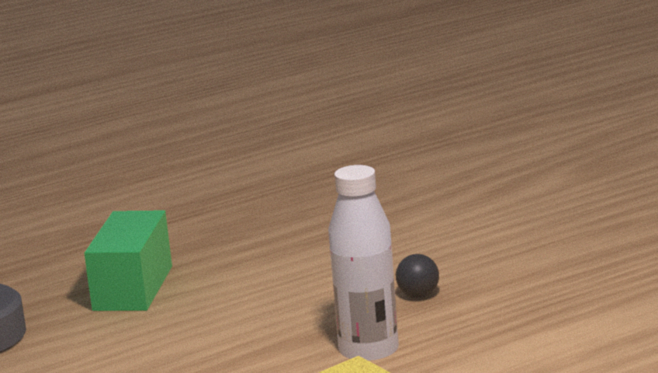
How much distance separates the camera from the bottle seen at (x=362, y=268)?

131 centimeters

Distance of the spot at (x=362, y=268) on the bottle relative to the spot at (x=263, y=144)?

51 centimeters

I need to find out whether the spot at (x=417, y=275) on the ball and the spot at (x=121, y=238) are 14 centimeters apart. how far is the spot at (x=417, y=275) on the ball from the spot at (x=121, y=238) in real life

25 centimeters

